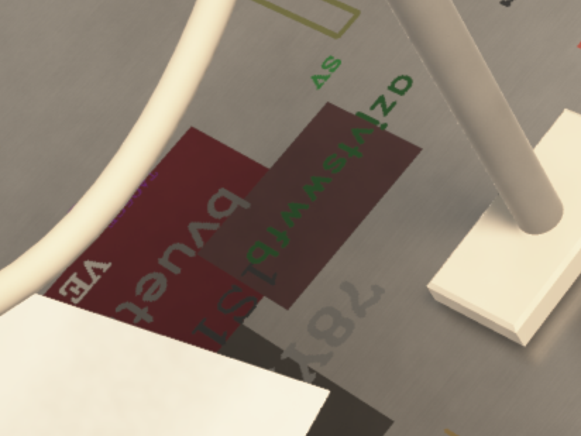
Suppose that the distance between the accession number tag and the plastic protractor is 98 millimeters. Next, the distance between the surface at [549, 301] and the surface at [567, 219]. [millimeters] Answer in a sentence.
That's roughly 37 millimeters.
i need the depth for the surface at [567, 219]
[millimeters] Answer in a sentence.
I'd say 775 millimeters.
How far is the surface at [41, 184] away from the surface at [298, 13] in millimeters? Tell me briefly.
Roughly 158 millimeters in a straight line.
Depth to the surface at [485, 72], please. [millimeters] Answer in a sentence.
I'd estimate 707 millimeters.
